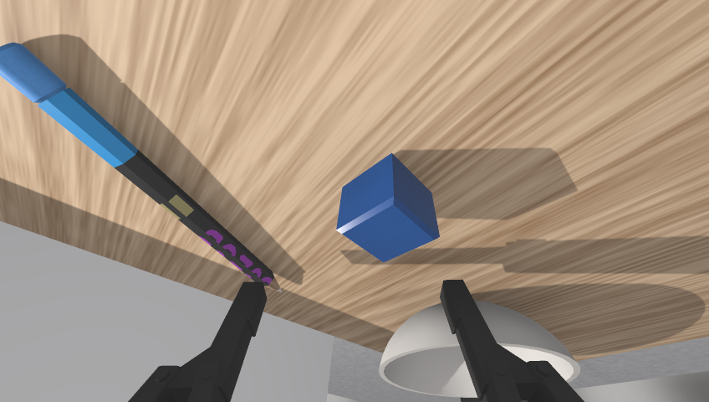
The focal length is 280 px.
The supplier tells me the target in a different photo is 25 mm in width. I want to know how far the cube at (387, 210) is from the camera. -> 84 mm.
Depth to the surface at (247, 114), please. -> 92 mm.
